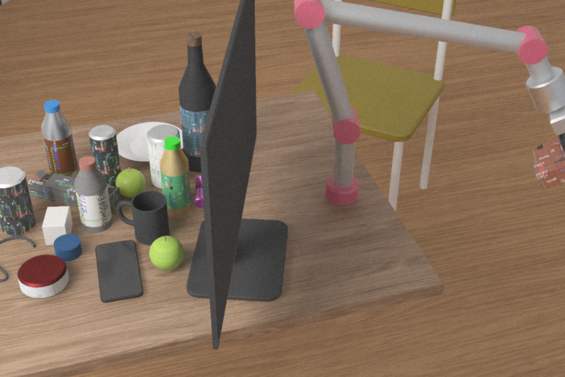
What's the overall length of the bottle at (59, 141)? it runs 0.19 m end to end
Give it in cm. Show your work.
Physical size = 19.0 cm (given)
There's nothing to calculate: the length is 19.0 cm.
